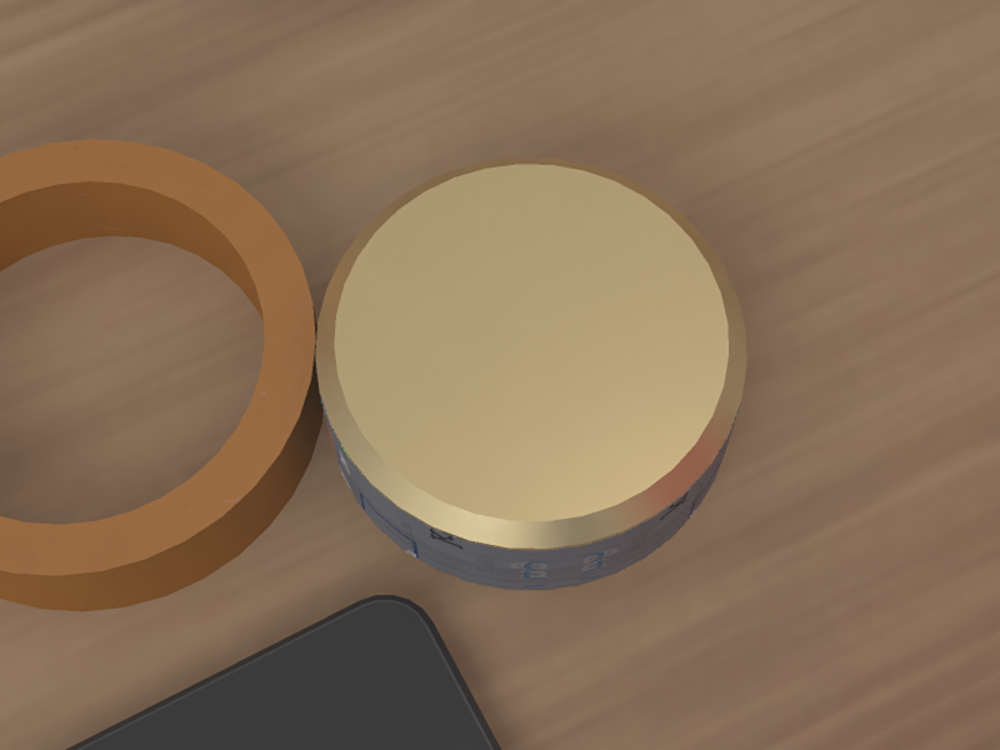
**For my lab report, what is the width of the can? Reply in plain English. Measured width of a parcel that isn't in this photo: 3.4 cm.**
The true width of the can is 8.4 cm.

